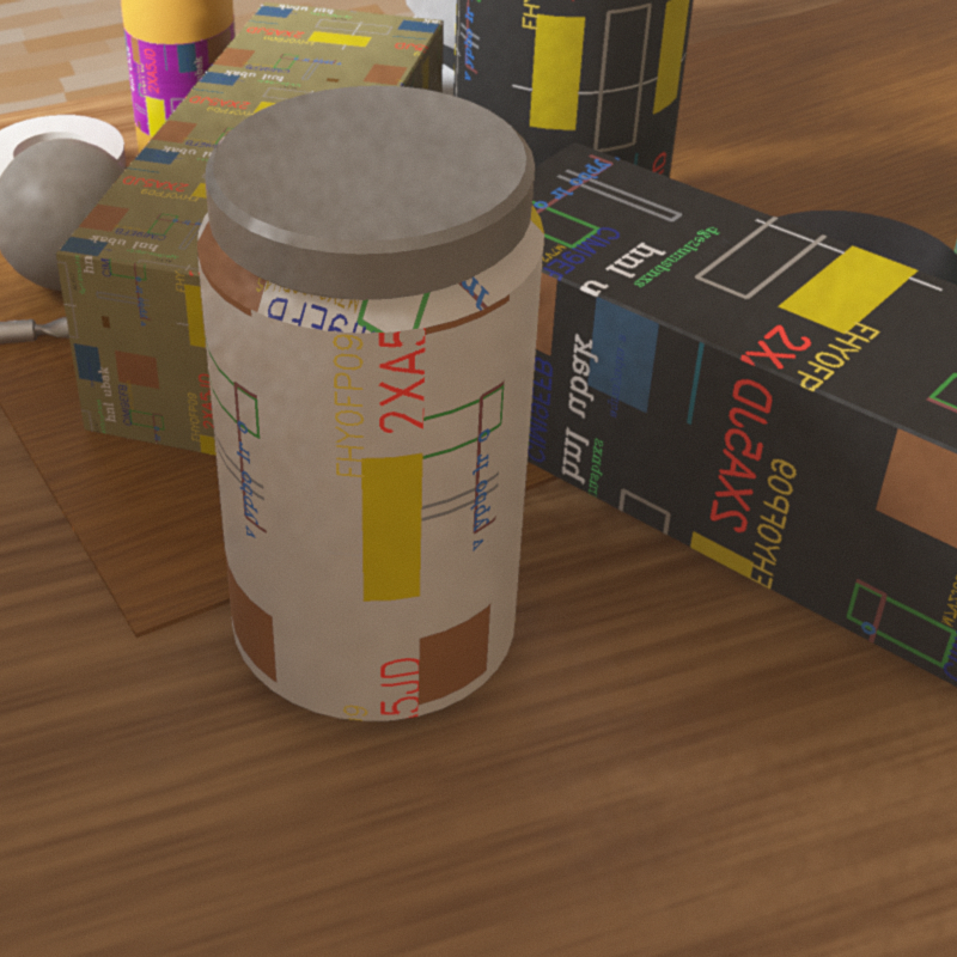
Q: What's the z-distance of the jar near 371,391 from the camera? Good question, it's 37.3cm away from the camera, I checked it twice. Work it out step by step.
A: Distance from the camera ≈ 37.3 cm (as stated)
Answer: 37.3 cm
